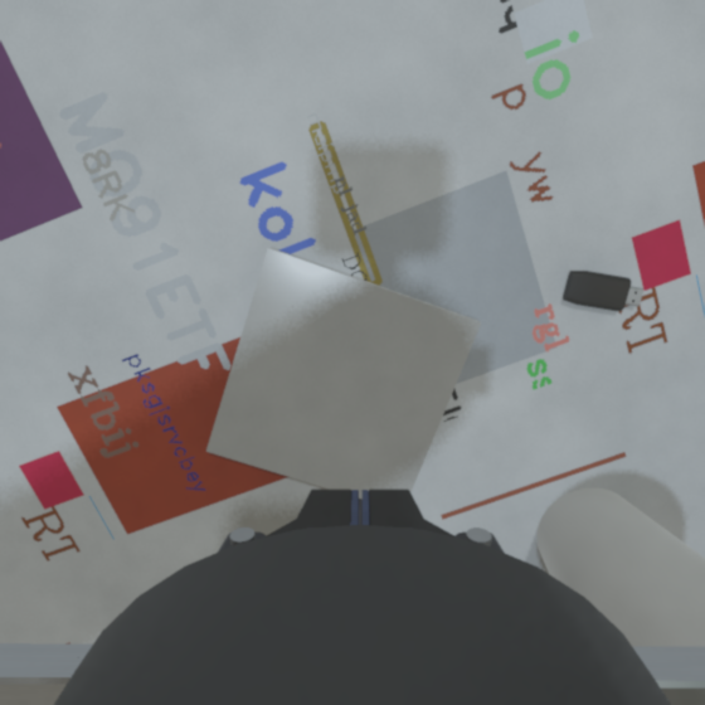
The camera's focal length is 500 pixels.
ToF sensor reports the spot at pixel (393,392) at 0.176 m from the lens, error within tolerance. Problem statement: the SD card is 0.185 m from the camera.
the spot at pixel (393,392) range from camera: 0.176 m
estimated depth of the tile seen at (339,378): 0.174 m
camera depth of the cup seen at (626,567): 0.146 m
